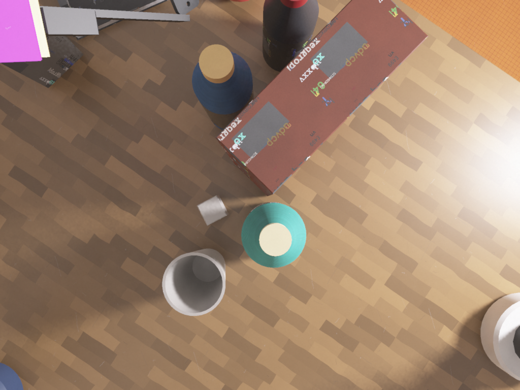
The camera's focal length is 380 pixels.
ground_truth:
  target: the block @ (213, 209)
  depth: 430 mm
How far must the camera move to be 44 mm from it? That would be 386 mm.
